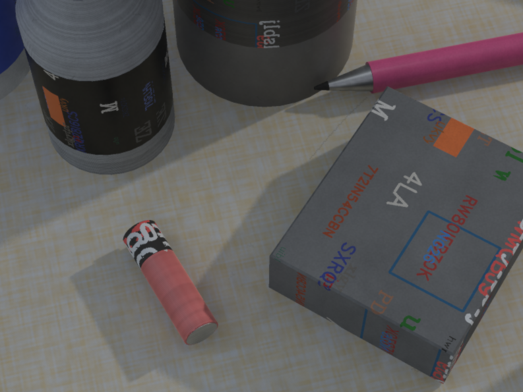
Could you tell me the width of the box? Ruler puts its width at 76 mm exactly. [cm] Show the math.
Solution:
Actual size: about 7.6 cm, as given
Answer: 7.6 cm
